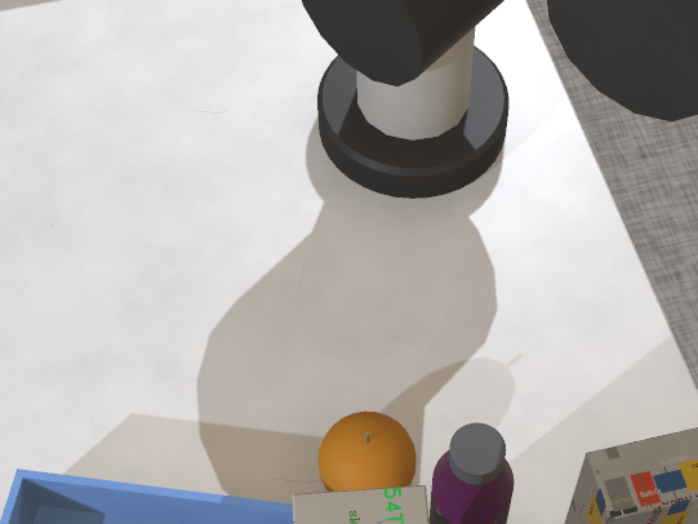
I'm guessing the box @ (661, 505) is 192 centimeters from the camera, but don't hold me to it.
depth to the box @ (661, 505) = 63.3 centimeters
